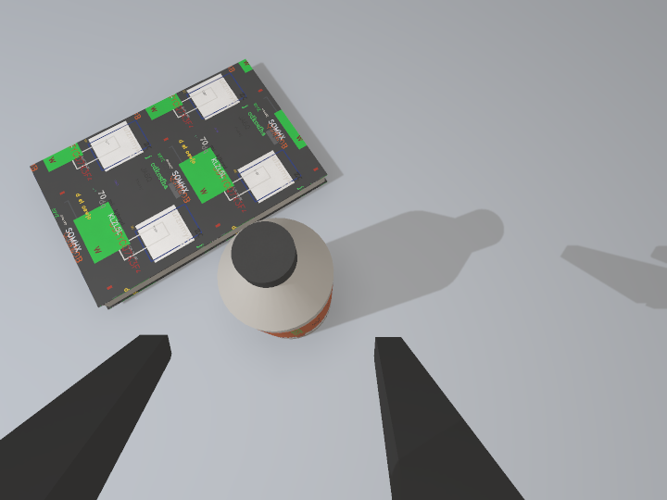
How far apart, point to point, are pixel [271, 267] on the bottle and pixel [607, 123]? 15.2 inches or so.
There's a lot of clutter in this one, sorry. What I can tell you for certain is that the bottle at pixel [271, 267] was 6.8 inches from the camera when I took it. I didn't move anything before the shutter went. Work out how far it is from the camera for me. 6.8 inches.
